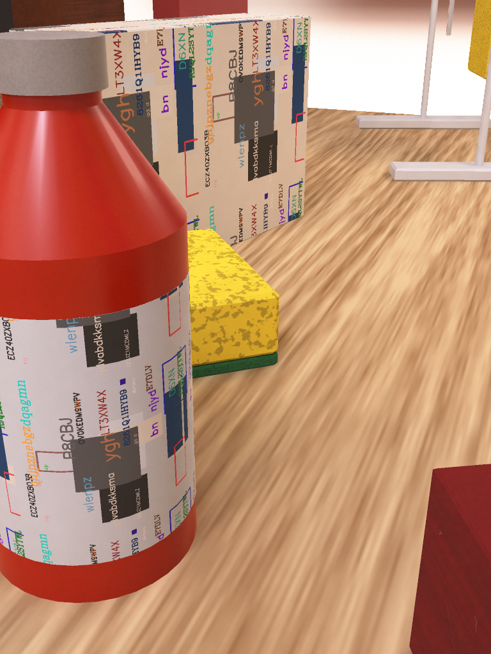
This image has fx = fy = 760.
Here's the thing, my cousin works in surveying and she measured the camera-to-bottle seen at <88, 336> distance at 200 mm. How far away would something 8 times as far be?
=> 1600 mm
